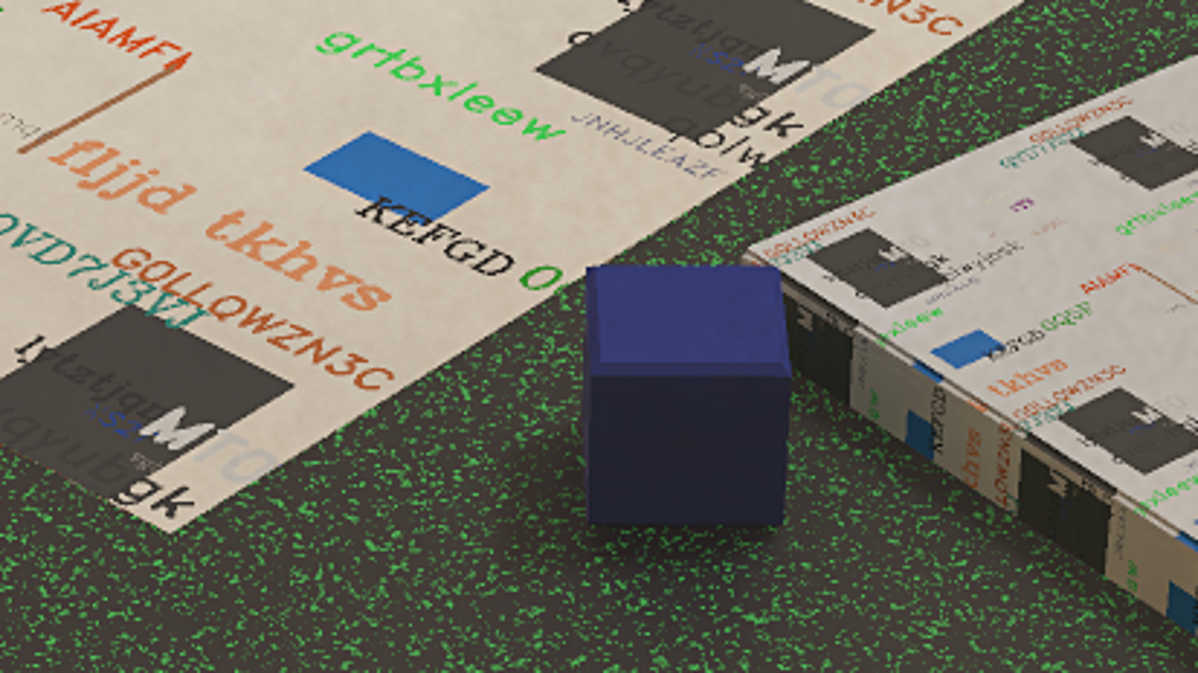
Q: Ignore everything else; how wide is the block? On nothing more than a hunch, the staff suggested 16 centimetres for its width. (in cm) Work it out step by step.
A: Distance ≈ 78.2 cm
Opposite edges: (584, 395), (787, 395)
Size in the image = 787 - 584 = 203 px
Focal length ≈ 5450 px
Physical size = distance × size in the image / focal length = 78.2 × 203 / 5450 = 2.9 cm
